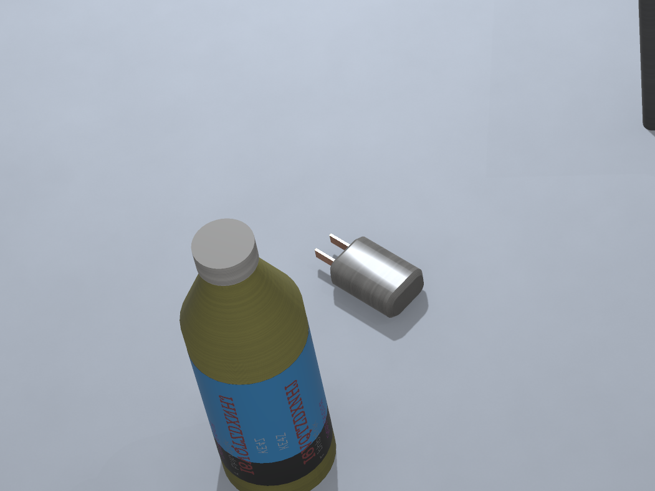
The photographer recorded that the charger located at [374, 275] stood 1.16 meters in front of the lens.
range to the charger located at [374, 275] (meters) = 1.16
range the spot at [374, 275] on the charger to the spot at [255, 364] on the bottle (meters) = 0.16
